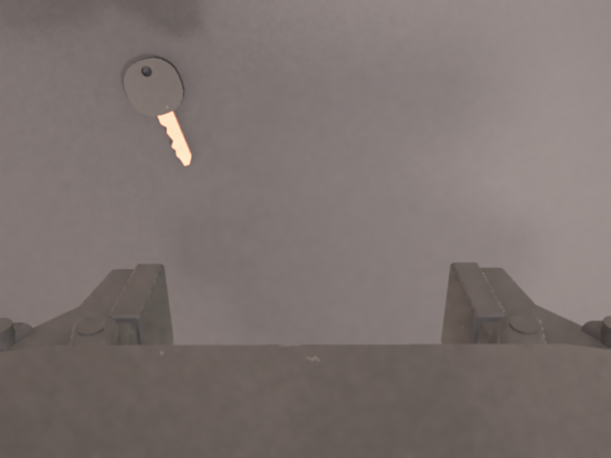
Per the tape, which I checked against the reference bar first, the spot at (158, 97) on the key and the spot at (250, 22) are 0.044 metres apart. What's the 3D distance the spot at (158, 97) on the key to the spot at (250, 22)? 0.044 metres.
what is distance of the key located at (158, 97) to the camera 0.212 metres.
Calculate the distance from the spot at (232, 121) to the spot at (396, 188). 0.071 metres.
